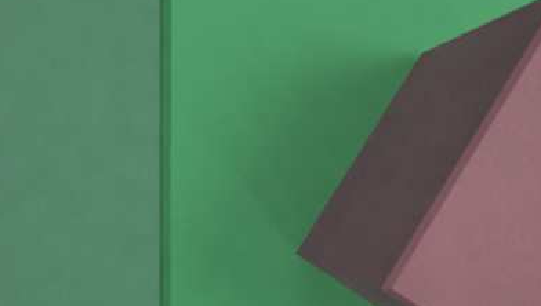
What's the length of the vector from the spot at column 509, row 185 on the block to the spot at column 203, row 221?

3.2 inches

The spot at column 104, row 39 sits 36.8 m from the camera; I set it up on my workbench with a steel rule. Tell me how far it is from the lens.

Roughly 36.8 inches. The 36.8 m figure must have the wrong number or unit.

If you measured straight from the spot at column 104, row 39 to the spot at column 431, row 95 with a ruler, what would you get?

33.7 inches

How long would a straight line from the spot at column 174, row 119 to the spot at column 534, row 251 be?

3.7 inches

